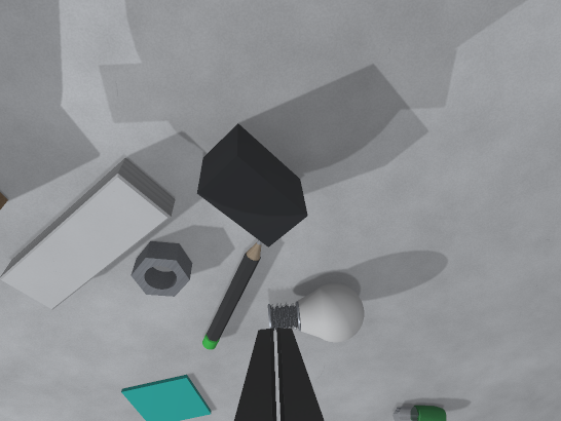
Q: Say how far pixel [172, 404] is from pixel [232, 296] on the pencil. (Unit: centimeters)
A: Approximately 12.1 centimeters.
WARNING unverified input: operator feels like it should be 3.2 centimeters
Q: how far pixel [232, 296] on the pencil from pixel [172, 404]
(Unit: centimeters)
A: Approximately 12.1 centimeters.
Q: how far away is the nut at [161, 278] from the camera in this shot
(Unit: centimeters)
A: Approximately 23 centimeters.
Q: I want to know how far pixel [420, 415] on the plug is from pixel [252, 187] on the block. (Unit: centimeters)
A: Approximately 24.5 centimeters.
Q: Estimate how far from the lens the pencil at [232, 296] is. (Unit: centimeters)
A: Approximately 23.7 centimeters.
